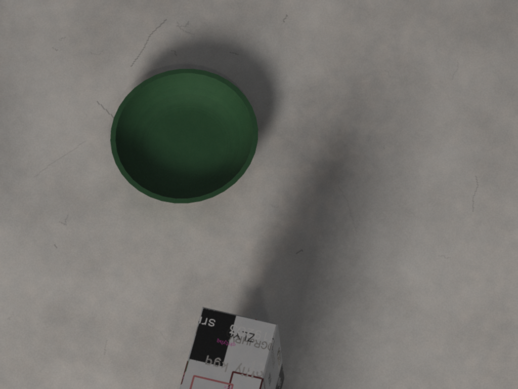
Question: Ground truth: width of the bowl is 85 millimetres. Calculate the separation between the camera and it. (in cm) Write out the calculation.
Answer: Actual span ≈ 8.5 cm, as given
Edge pixels: (111, 136), (257, 136)
Span in pixels = 257 - 111 = 146 px
Focal length ≈ 1840 px
Depth = focal length · actual span / span in pixels = 1840 · 8.5 / 146 = 107.1 cm
